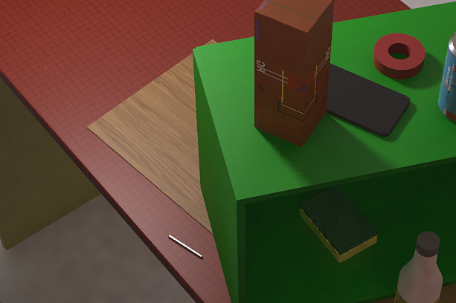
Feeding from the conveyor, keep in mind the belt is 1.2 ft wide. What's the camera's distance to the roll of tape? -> 5 ft
